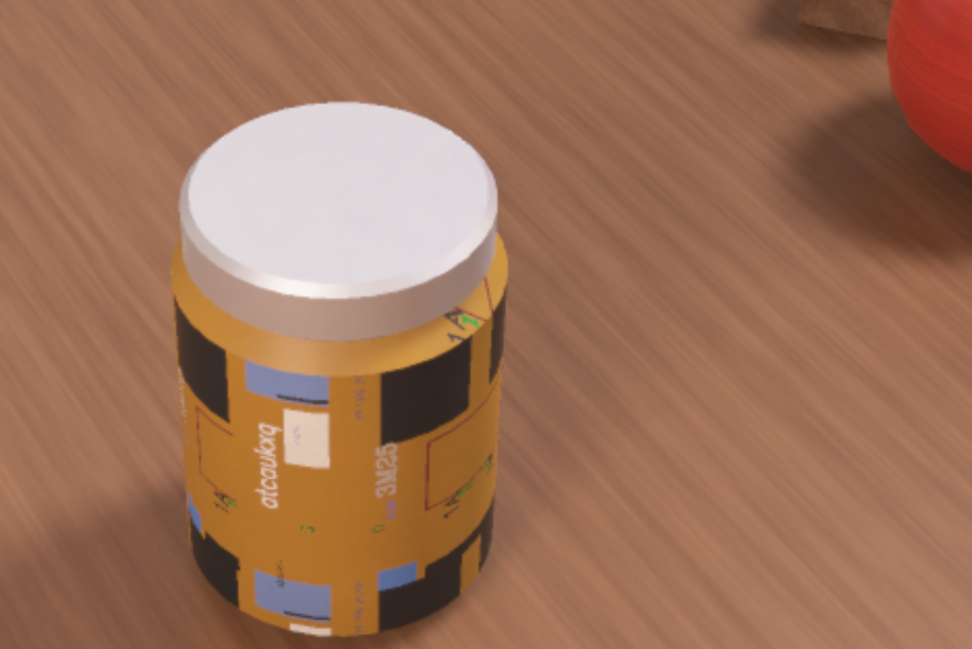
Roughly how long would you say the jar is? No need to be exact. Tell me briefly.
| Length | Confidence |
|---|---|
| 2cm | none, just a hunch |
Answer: Probably 12cm.
